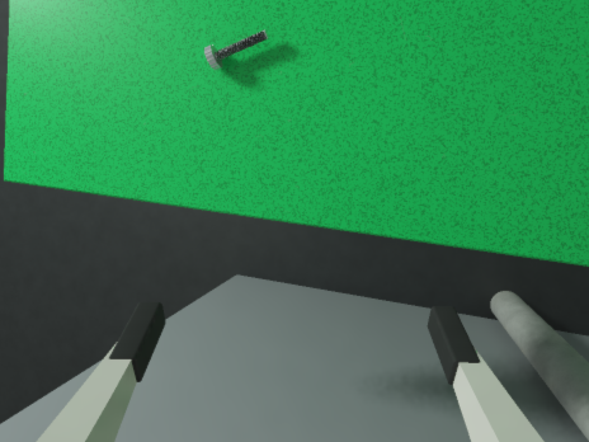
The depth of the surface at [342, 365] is 85 cm.
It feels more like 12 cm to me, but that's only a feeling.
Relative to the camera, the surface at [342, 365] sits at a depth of 85 cm.
